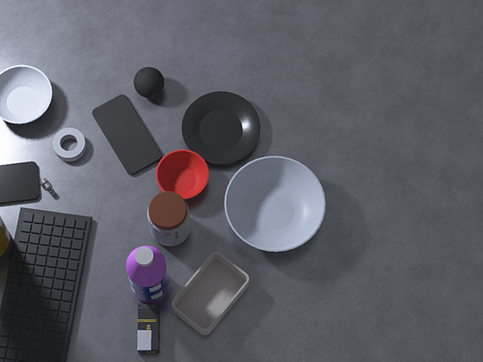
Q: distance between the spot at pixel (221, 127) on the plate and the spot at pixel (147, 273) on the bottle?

37 centimetres

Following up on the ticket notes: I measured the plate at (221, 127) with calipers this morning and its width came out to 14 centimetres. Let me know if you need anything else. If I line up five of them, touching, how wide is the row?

70 centimetres

